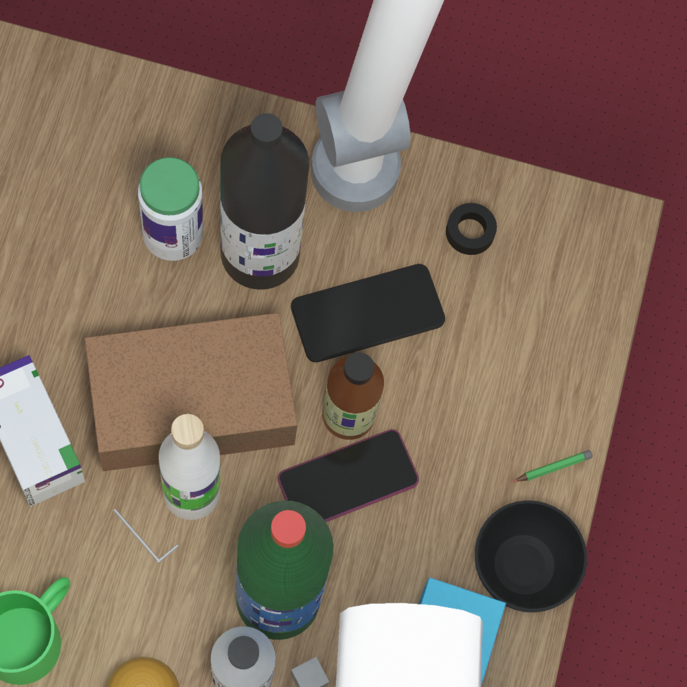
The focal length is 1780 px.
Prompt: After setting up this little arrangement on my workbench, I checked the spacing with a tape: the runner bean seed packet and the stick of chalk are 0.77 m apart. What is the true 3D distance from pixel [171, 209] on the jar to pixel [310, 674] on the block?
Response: Just about 0.5 m.

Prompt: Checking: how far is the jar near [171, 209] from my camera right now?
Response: 1.84 m or so.

